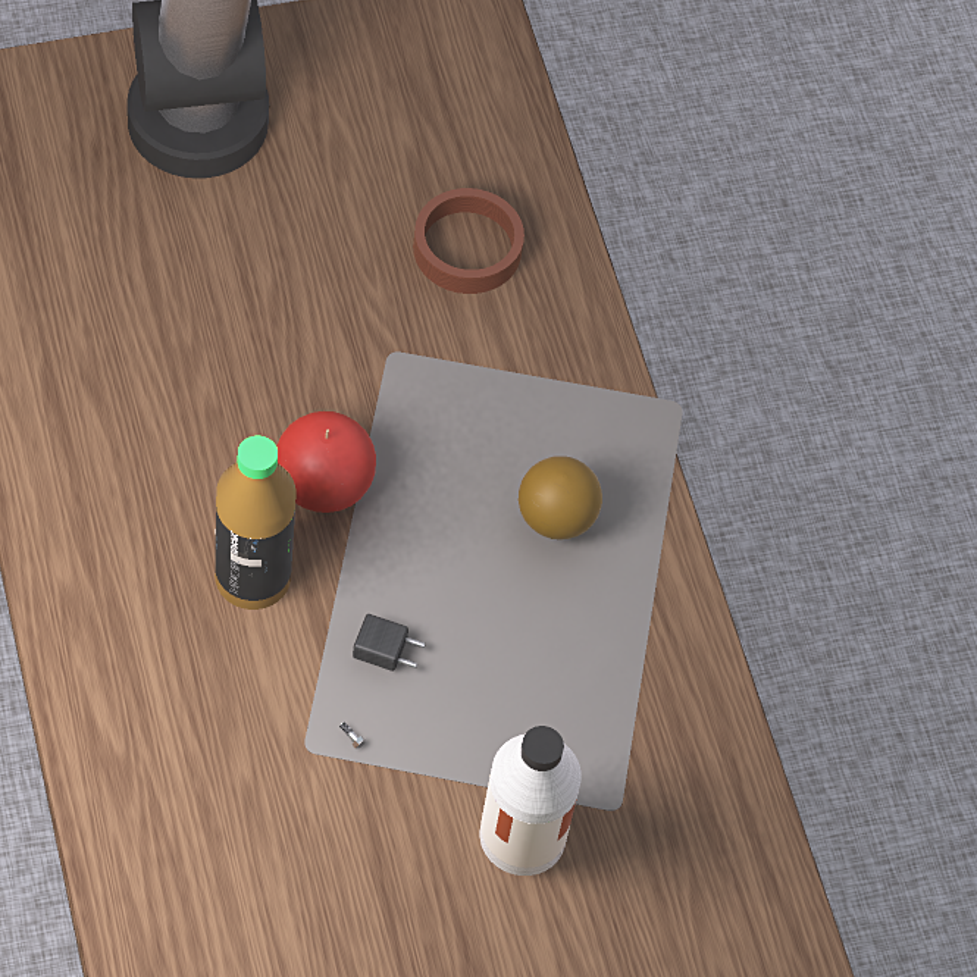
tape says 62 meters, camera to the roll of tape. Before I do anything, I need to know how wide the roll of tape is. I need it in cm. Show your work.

62 meters can't be right, so I'll go by the picture.
Distance from the camera ≈ 266.5 cm
Opposite edges: (414, 233), (521, 248)
Apparent size = √((521 − 414)² + (248 − 233)²) = 108 px
Focal length ≈ 3170 px
True size = distance from the camera × apparent size ÷ focal length = 266.5 × 108 ÷ 3170 = 9.1 cm
